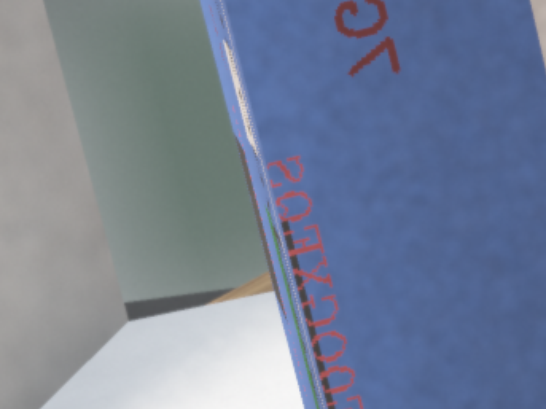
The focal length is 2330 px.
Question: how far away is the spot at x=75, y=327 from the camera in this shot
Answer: Approximately 68.4 centimetres.

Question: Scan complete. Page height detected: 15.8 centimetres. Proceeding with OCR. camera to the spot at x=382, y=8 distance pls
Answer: 22.8 centimetres.

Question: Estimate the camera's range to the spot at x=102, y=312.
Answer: It's roughly 71.2 centimetres from the lens.

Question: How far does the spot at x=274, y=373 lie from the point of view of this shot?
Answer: The spot at x=274, y=373 sits about 61 centimetres away.

